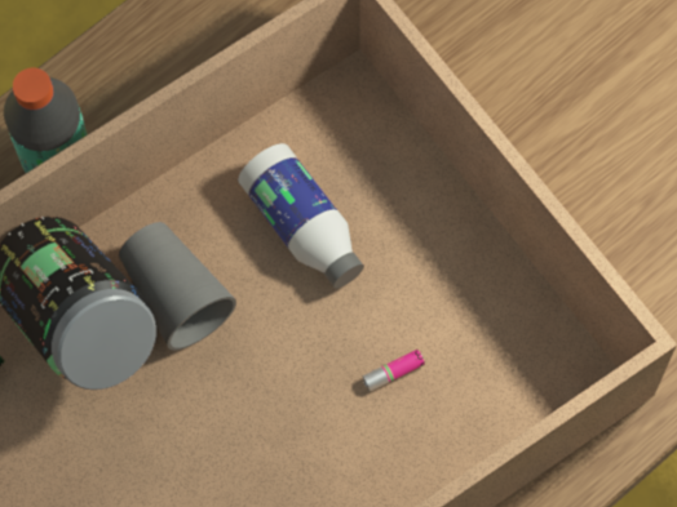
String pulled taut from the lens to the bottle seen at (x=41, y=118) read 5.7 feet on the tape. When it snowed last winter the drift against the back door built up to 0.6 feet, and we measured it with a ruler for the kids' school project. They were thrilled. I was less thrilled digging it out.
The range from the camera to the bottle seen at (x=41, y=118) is 5.7 feet.
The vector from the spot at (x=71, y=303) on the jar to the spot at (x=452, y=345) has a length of 1.2 feet.
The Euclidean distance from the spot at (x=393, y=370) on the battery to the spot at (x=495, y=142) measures 0.7 feet.
